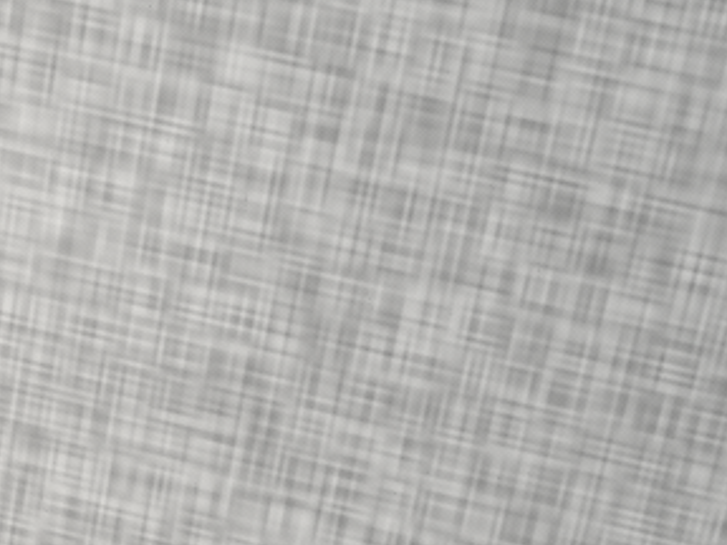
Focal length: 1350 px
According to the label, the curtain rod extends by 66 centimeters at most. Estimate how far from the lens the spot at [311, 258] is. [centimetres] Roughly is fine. Approx. 73 centimeters.
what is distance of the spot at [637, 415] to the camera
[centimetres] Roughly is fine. Approx. 71 centimeters.
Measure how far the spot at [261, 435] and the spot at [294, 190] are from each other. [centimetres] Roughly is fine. Approx. 14 centimeters.
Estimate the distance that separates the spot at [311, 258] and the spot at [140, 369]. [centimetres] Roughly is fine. Approx. 12 centimeters.
